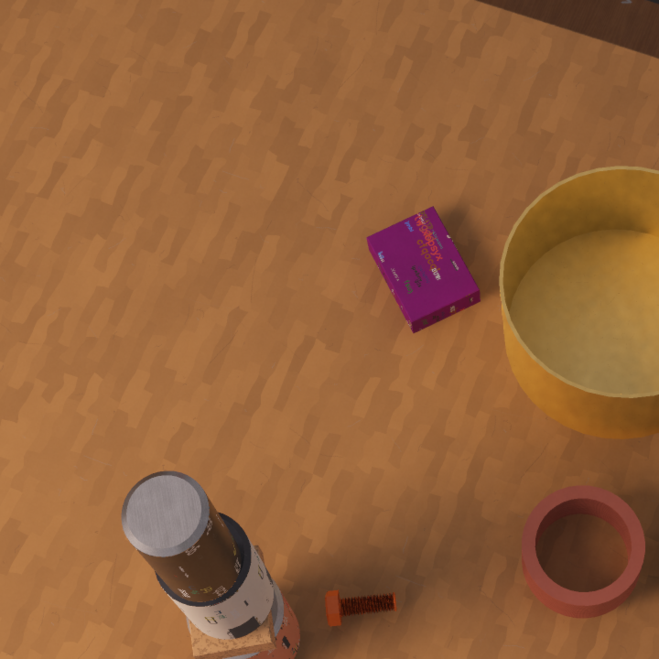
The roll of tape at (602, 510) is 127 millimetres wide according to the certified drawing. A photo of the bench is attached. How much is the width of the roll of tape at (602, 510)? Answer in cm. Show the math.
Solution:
True size ≈ 12.7 cm (from the question)
Answer: 12.7 cm
